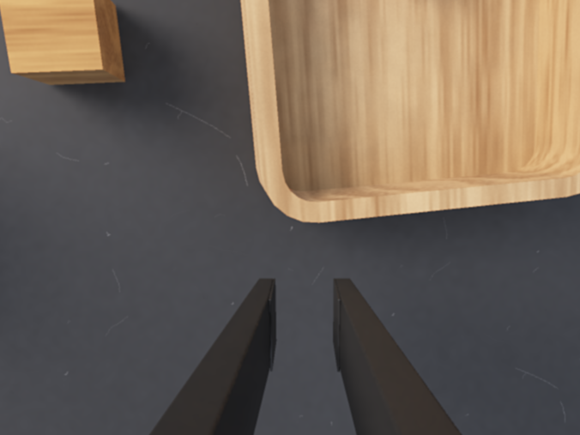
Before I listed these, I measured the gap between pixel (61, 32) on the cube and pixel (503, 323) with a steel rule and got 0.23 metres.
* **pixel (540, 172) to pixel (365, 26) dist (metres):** 0.099
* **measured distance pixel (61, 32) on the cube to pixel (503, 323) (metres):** 0.23
